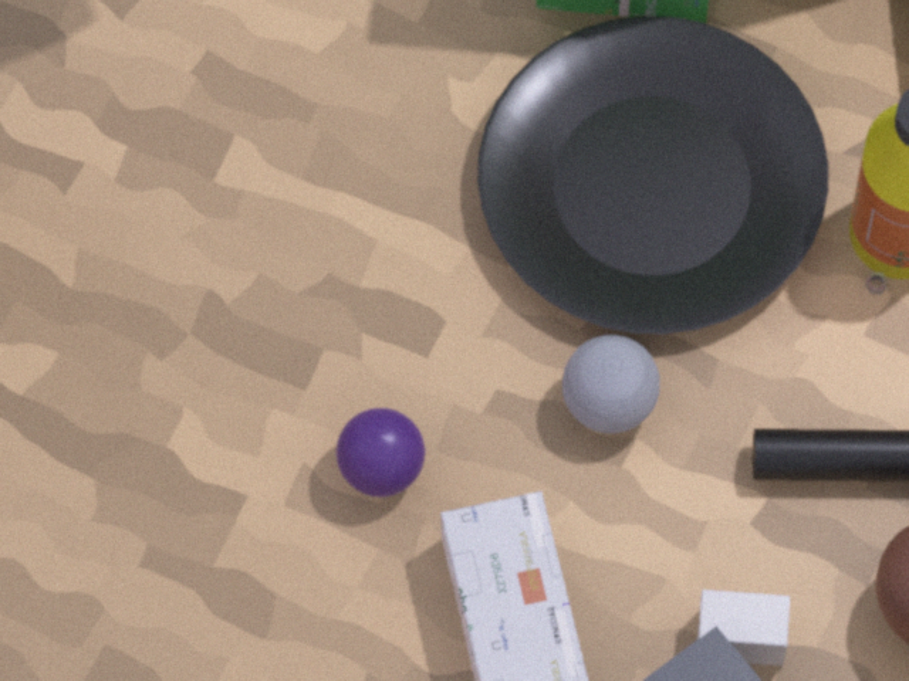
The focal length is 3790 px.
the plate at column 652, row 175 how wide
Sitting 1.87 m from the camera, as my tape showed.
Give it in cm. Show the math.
Depth = 187.0 cm (as stated)
Opposite edges: (477, 174), (827, 174)
Span in pixels = 827 - 477 = 350 px
Physical span = depth × span in pixels / focal length = 187.0 × 350 / 3790 = 17.3 cm
